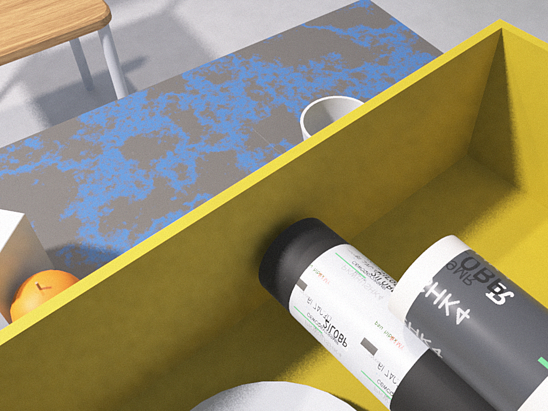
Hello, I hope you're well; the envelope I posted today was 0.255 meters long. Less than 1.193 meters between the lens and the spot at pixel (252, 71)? yep
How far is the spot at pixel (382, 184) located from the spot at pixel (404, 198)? roughly 0.067 meters
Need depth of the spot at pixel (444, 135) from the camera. roughly 0.636 meters
